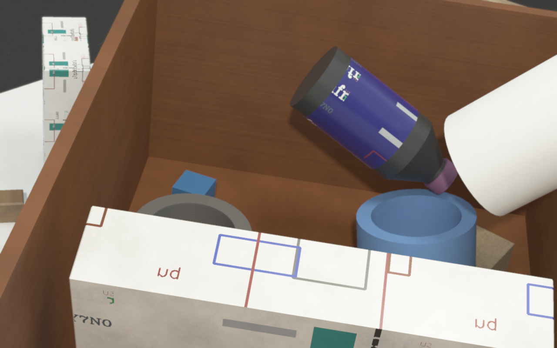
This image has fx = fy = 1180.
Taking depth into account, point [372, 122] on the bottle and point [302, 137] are 174 mm apart.
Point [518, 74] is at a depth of 1076 mm.
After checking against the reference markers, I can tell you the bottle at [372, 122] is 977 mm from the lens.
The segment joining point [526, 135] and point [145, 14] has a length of 348 mm.
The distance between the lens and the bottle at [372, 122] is 977 mm.
